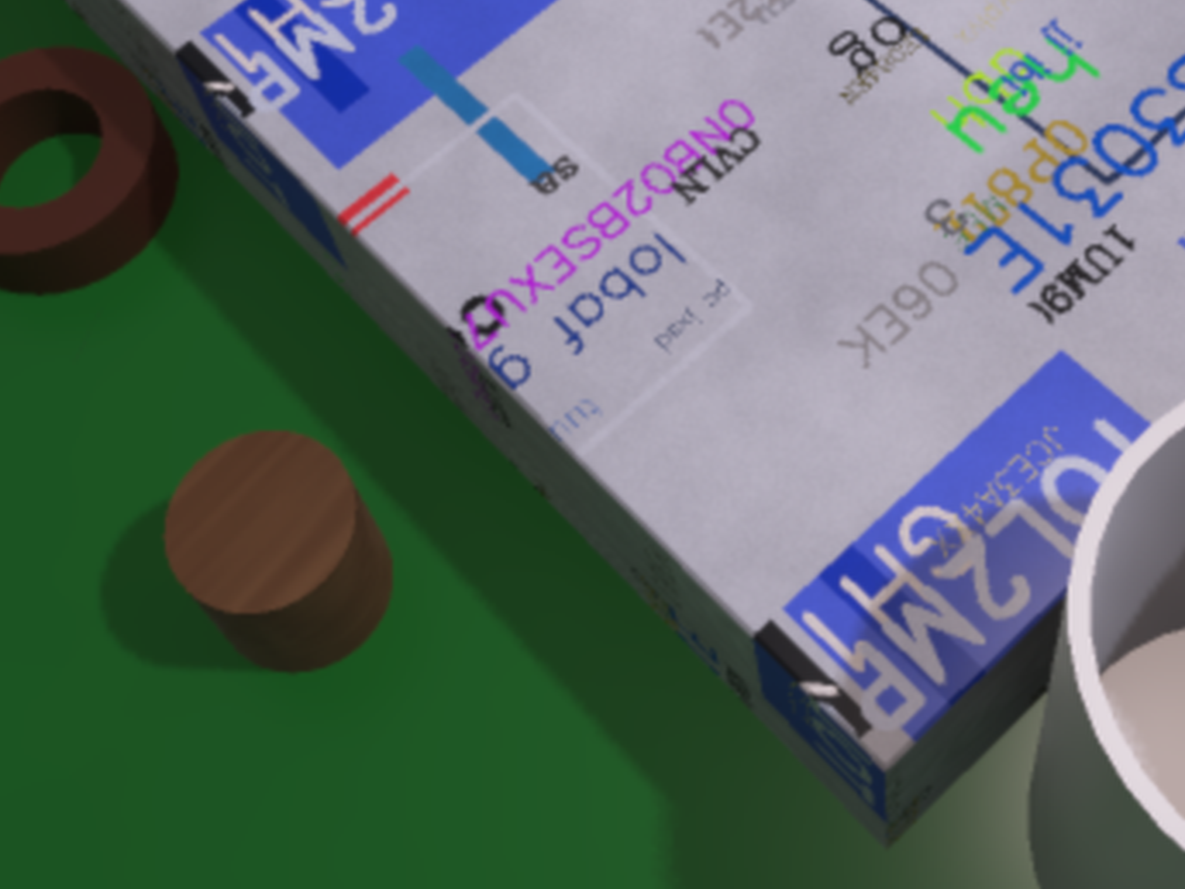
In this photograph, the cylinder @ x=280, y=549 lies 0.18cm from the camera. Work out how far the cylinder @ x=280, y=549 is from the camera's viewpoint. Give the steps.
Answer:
0.18cm can't be right, so I'll go by the picture.
Physical span ≈ 3.5 cm
Endpoints: (198, 599), (362, 505)
Span in the image = sqrt((362 - 198)^2 + (599 - 505)^2) = 189 px
Focal length ≈ 2030 px
Distance from the camera = focal length * physical span / span in the image = 2030 * 3.5 / 189 = 37.6 cm
